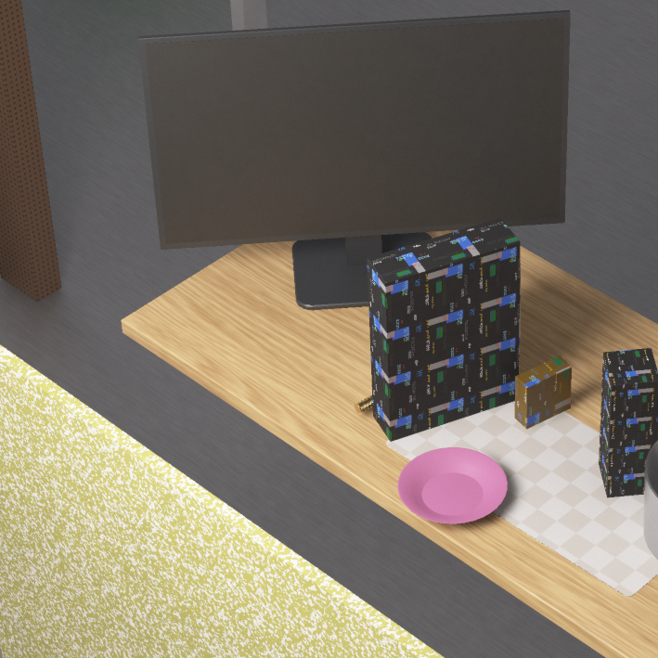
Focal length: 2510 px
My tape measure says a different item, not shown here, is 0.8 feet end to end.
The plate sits 11 feet from the camera.
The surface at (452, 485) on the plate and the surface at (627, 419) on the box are 1 foot apart.
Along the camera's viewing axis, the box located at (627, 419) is 11 feet out.
